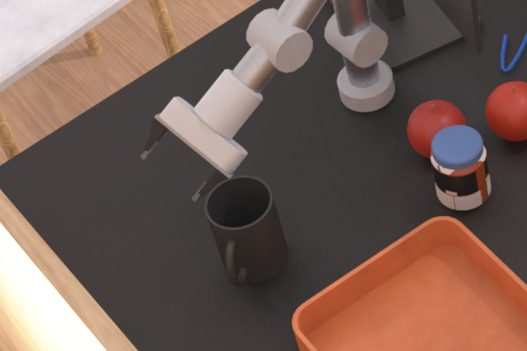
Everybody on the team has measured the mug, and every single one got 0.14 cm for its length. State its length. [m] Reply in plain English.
It looks closer to 0.14m, so I'd double-check that 0.14 cm.

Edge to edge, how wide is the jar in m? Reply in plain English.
0.07m or so.

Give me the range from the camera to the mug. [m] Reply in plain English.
Looks like 1.84m.

